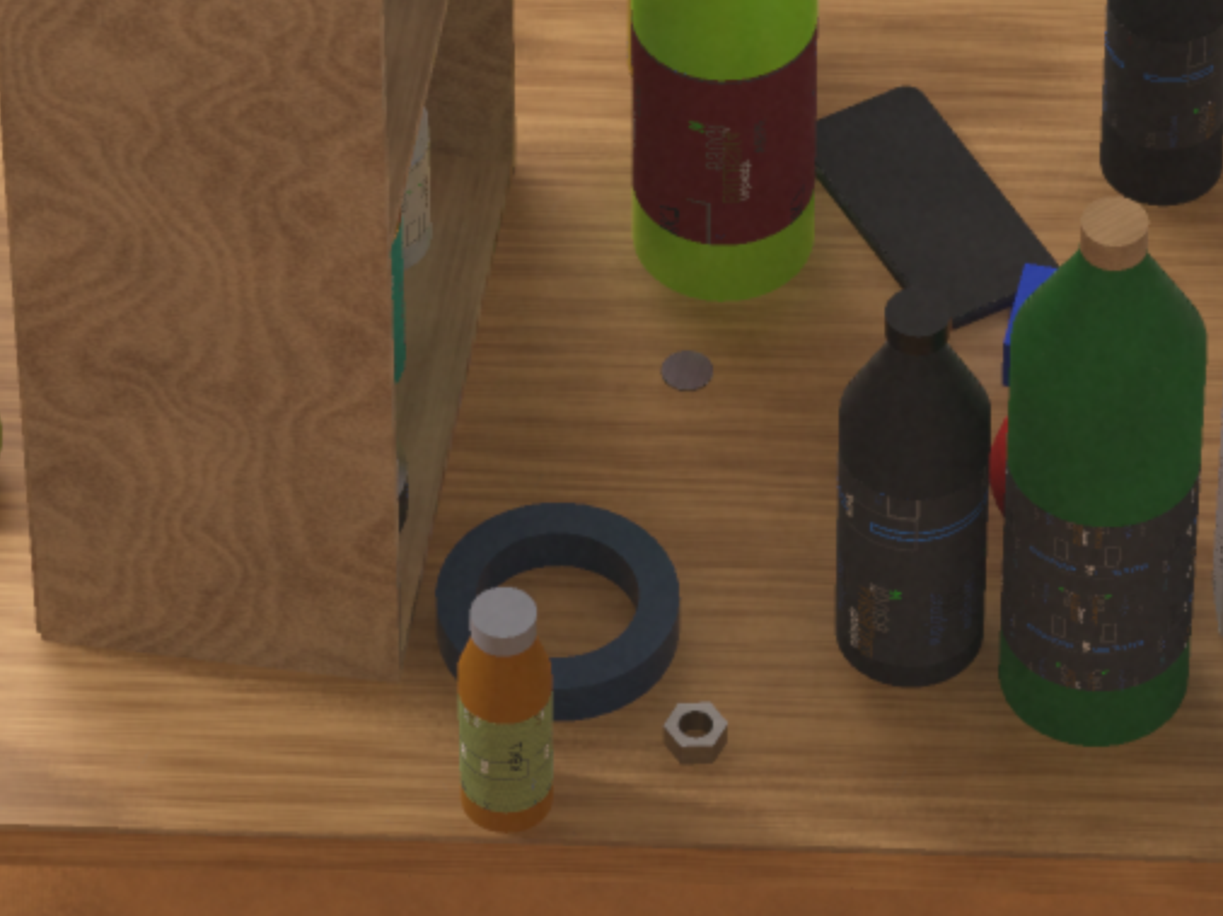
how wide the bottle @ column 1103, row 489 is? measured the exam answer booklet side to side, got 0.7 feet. 0.3 feet
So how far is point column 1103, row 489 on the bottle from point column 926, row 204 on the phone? The distance is about 1.2 feet.
